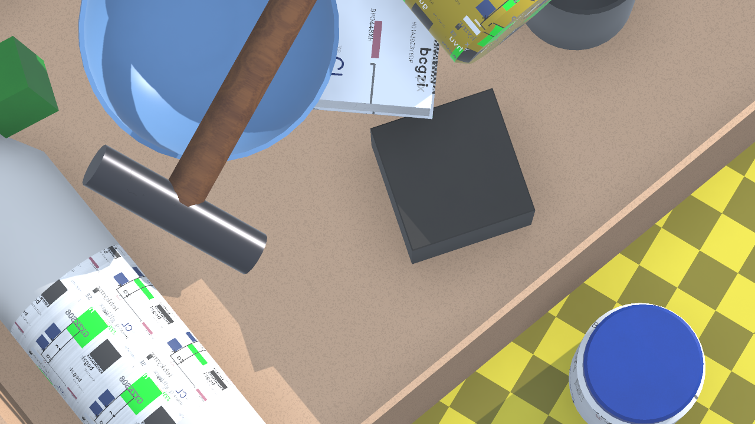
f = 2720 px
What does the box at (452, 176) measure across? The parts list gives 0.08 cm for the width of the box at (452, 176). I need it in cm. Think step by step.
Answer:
0.08 cm can't be right, so I'll go by the picture.
Distance ≈ 170.8 cm
Endpoints: (389, 196), (515, 154)
Size in the image = √((515 − 389)² + (196 − 154)²) = 133 px
Physical size = distance × size in the image ÷ focal length = 170.8 × 133 ÷ 2720 = 8.4 cm
